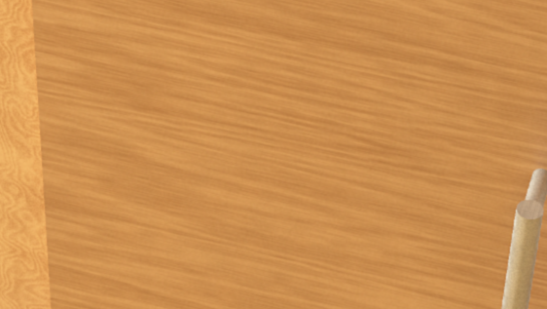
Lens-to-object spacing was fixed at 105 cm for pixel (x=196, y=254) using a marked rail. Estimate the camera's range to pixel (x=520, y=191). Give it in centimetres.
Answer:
Approximately 96 cm.
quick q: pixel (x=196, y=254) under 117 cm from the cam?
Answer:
Yep.
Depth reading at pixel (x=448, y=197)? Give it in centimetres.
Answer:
Approximately 98 cm.
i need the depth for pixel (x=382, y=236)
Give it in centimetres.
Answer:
Approximately 101 cm.
